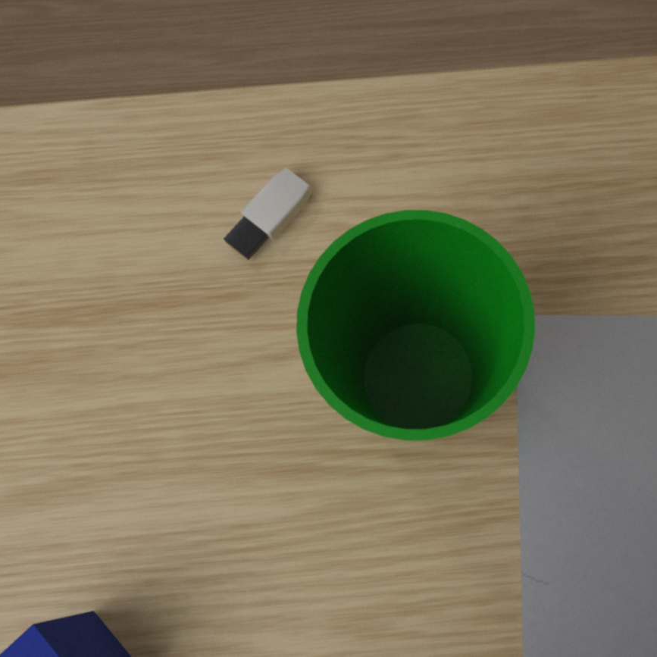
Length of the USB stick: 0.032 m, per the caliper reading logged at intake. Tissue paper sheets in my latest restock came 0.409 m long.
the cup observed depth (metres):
0.266
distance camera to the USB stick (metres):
0.272
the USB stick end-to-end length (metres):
0.032
